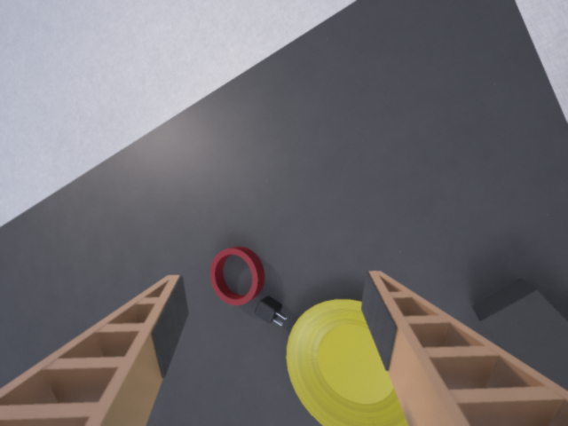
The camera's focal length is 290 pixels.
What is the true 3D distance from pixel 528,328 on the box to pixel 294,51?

Approximately 46.5 centimetres.

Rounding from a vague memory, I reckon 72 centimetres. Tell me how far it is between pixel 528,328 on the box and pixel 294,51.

It comes to 46.5 centimetres.

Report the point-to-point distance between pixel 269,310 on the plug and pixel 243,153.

Looks like 26.1 centimetres.

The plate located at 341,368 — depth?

Approximately 42.6 centimetres.

